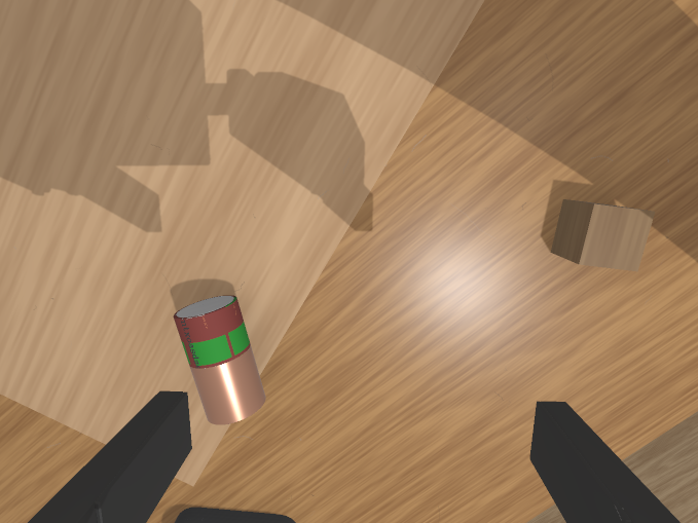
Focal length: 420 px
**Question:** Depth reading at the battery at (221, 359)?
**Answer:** 212 mm.

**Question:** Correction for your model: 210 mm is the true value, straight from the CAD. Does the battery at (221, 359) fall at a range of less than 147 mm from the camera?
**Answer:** No.

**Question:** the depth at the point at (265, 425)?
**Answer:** 254 mm.

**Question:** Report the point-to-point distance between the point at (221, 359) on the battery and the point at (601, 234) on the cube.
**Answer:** 193 mm.

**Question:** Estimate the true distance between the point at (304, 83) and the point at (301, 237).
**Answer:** 78 mm.

